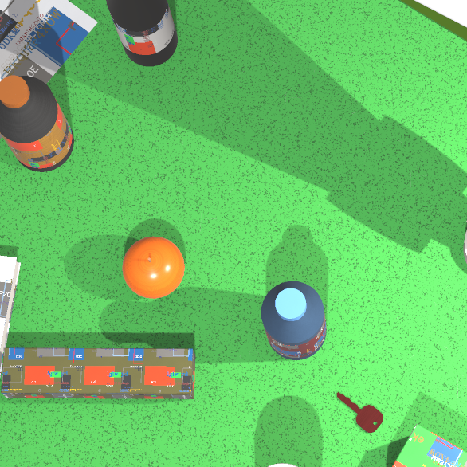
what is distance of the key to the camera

around 6.6 feet

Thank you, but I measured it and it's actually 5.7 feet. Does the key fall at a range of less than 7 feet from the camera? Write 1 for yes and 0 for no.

1

